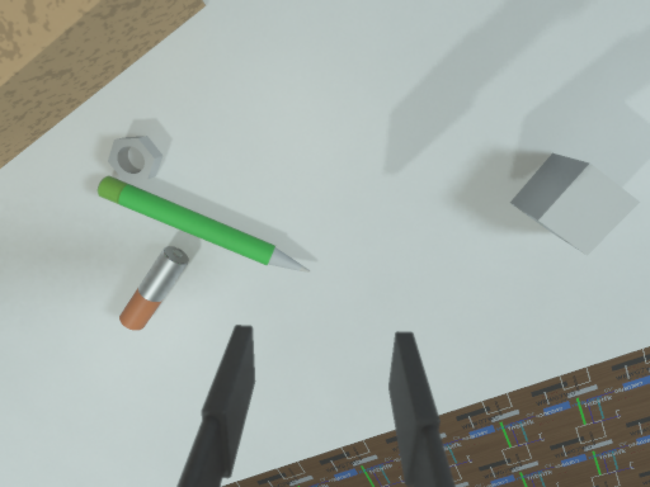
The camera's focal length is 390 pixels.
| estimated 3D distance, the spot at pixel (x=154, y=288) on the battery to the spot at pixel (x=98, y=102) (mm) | 93 |
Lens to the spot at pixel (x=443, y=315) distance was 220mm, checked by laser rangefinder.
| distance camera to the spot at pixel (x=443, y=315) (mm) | 220 |
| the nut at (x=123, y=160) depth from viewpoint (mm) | 188 |
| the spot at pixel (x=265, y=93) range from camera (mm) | 180 |
